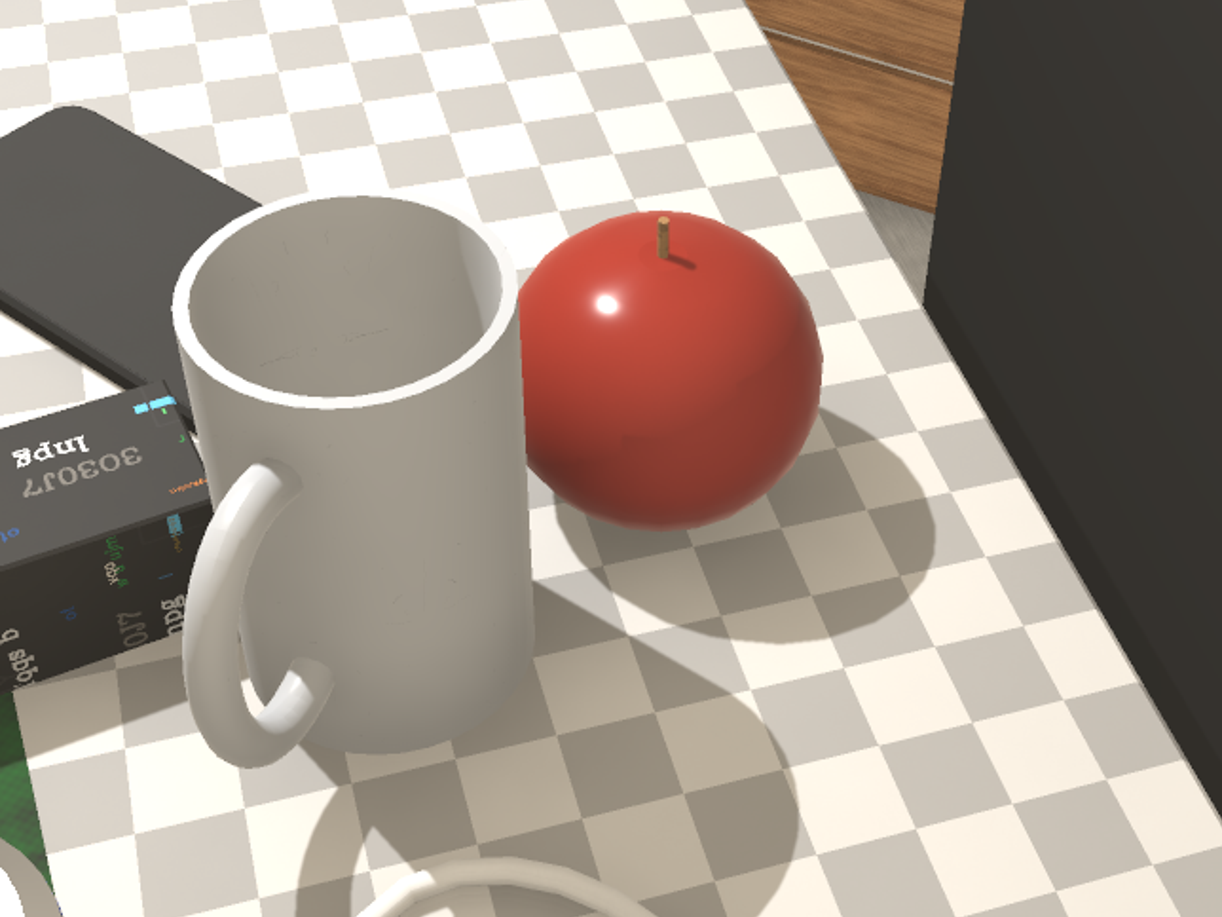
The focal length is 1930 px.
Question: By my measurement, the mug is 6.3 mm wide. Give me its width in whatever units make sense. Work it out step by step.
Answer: 6.3 mm can't be right, so I'll go by the picture.
Depth ≈ 39.1 cm
Edges: (208, 482), (526, 466)
Span in the image = sqrt((526 - 208)^2 + (482 - 466)^2) = 318 px
True span = depth * span in the image / focal length = 39.1 * 318 / 1930 = 6.4 cm
